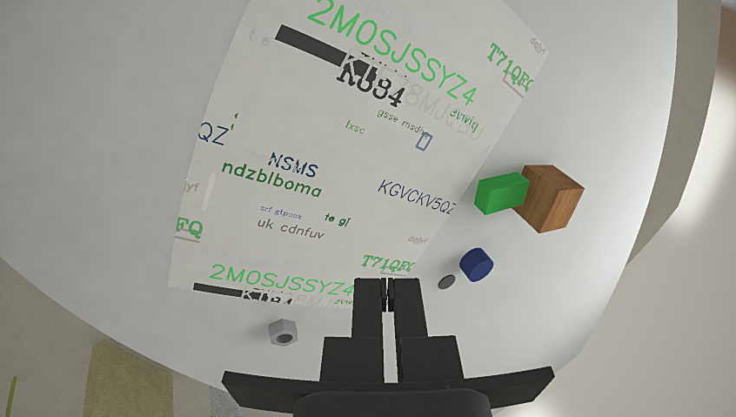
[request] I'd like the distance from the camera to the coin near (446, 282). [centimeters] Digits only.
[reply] 33.7
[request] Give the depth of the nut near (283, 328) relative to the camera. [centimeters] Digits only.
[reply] 27.2
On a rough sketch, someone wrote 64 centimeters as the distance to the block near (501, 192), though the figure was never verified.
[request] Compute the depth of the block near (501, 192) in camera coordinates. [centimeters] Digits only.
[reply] 25.9
